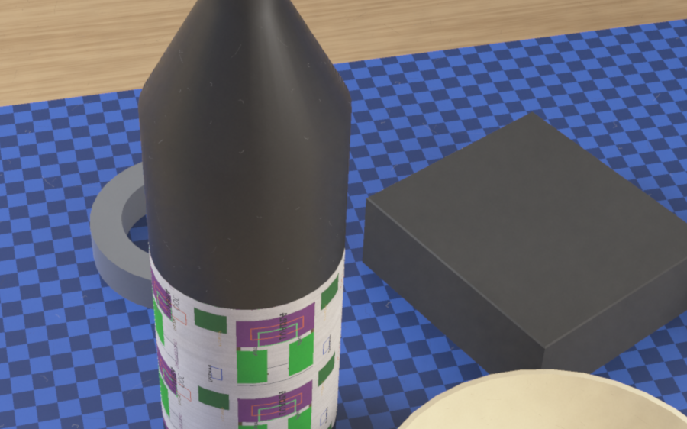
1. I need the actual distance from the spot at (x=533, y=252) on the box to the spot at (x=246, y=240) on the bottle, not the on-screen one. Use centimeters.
25.4 centimeters
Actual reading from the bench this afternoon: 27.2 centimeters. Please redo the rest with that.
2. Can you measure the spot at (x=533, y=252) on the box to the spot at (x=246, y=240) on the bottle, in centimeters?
27.2 centimeters
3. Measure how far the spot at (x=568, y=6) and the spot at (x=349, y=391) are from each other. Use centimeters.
160.5 centimeters
